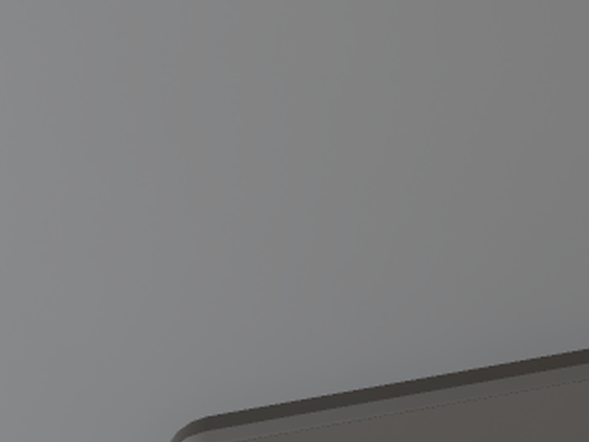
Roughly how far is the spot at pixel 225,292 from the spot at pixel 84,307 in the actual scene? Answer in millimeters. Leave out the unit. 23
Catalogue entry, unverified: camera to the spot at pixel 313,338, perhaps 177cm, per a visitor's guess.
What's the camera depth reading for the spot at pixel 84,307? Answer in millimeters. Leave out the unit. 158
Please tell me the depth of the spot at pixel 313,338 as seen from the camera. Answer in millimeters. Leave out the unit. 160
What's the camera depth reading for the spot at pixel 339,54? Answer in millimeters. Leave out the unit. 146
